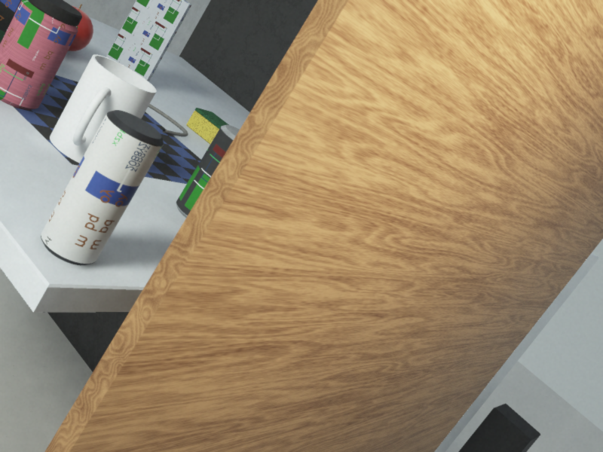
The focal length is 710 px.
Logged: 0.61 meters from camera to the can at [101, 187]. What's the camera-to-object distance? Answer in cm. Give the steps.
Distance from the camera ≈ 61.0 cm (your figure)
Answer: 61.0 cm
